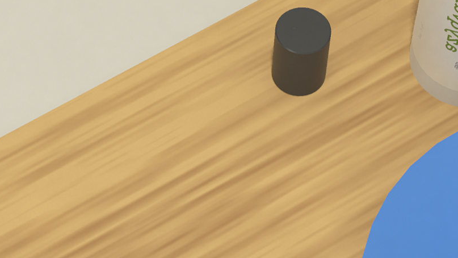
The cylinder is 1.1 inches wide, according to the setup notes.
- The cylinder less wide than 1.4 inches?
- Yes.
